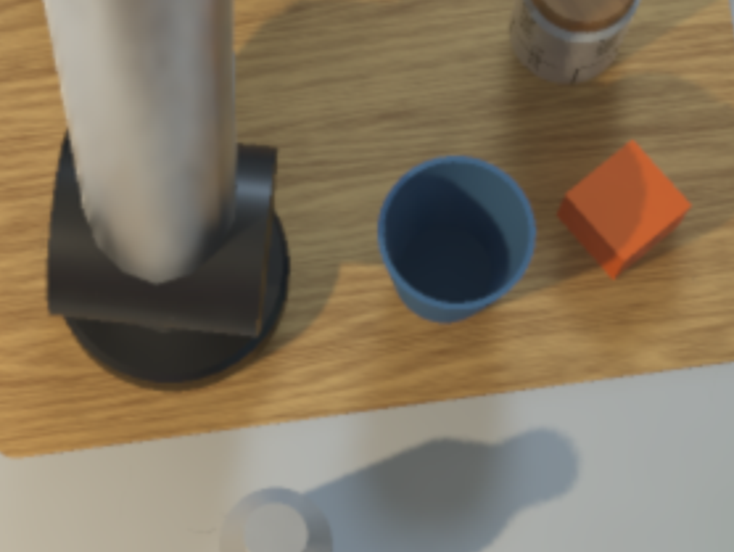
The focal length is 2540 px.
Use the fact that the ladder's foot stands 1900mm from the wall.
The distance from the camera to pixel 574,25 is 1282mm.
